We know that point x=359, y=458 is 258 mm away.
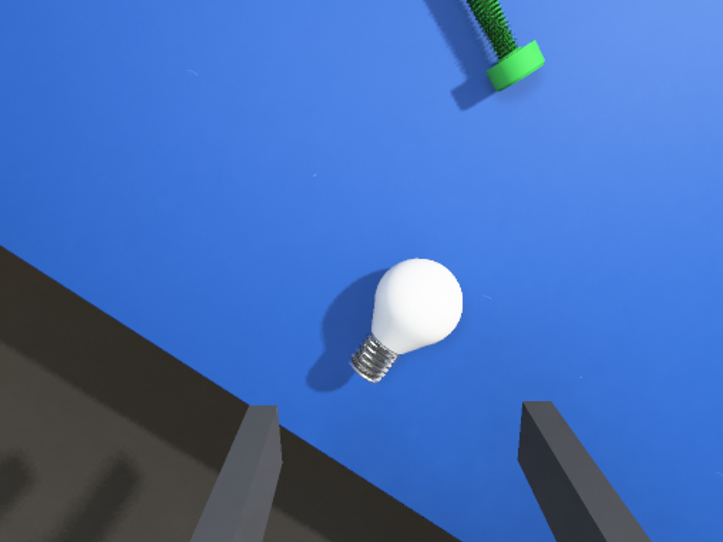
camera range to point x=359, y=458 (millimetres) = 258
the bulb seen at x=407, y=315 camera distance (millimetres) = 194
